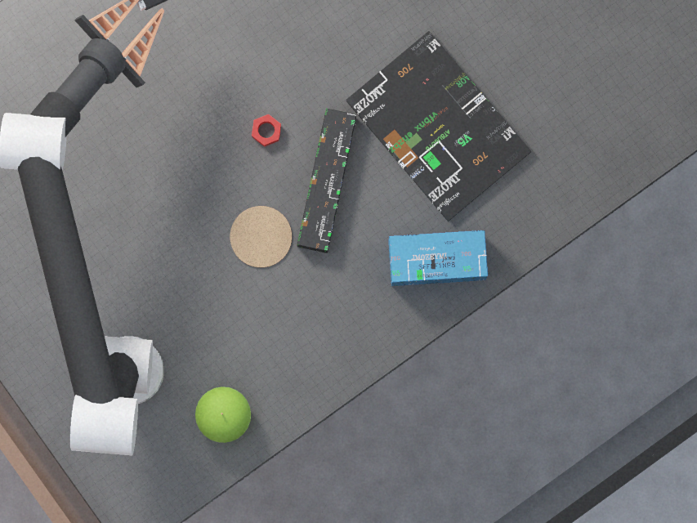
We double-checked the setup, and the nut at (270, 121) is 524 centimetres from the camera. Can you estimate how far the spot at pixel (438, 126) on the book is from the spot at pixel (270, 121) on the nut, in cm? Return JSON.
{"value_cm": 30}
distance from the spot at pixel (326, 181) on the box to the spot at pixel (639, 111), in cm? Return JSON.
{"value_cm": 58}
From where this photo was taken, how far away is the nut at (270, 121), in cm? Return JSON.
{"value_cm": 524}
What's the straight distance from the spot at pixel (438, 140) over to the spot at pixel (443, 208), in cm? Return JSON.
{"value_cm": 12}
